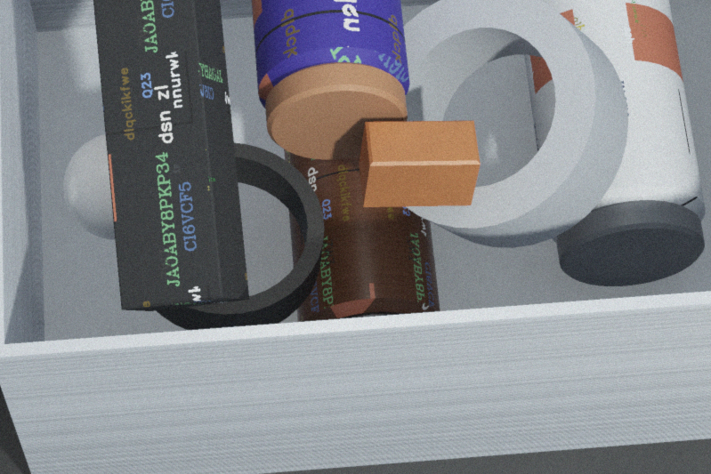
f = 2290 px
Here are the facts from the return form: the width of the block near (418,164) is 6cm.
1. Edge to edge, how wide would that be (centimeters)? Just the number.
6
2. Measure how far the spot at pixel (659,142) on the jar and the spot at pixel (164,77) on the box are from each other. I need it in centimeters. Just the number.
28
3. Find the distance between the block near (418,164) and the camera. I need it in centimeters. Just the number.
111
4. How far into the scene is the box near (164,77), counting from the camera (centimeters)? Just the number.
108
